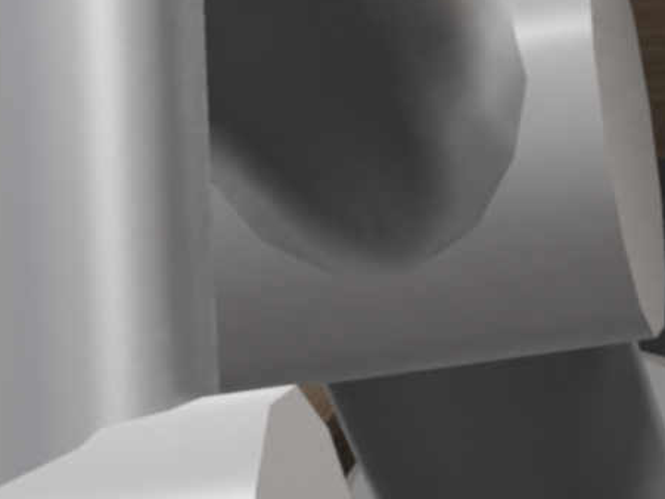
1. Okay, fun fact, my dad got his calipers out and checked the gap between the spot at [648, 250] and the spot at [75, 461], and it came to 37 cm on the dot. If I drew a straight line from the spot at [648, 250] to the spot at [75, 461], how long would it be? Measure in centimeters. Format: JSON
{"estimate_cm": 37}
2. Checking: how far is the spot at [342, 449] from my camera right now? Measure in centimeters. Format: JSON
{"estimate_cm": 112}
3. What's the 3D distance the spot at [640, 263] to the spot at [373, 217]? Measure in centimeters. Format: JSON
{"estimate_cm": 7}
